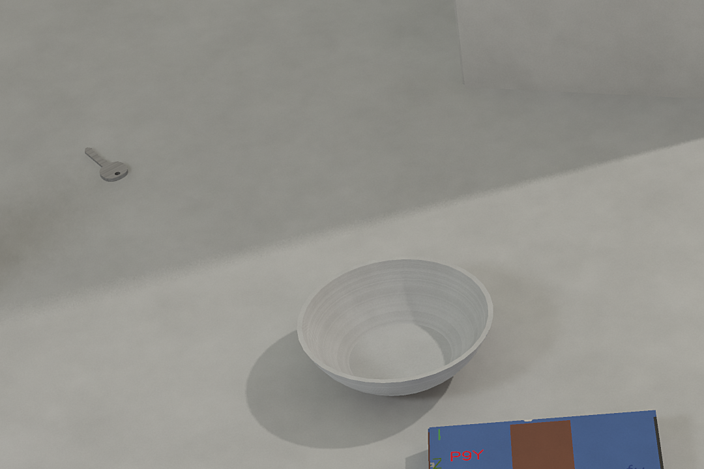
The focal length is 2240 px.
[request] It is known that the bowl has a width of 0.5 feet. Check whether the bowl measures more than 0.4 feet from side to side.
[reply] Yes.
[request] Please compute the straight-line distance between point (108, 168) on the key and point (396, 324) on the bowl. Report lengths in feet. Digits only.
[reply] 1.2
